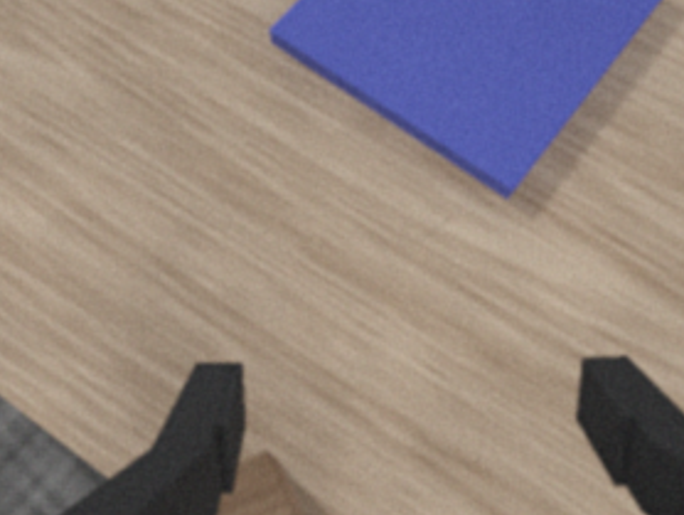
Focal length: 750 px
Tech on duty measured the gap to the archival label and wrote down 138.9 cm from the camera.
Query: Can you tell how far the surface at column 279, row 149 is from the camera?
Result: around 22.2 cm
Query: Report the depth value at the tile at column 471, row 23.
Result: around 22.8 cm
